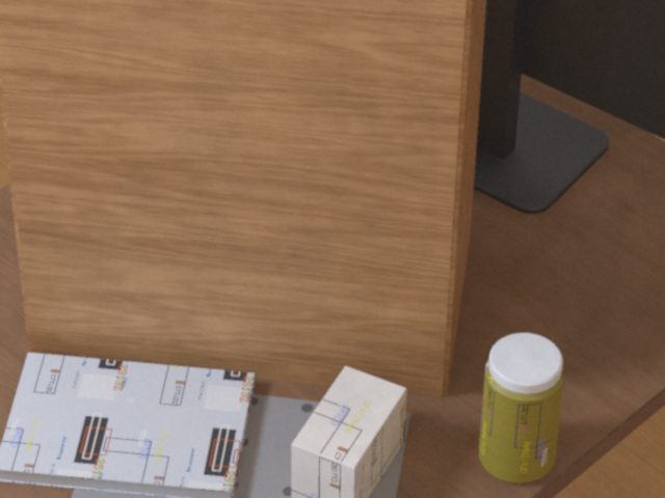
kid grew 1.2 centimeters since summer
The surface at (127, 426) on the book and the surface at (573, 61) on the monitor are 64 centimeters apart.
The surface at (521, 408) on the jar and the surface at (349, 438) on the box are 17 centimeters apart.
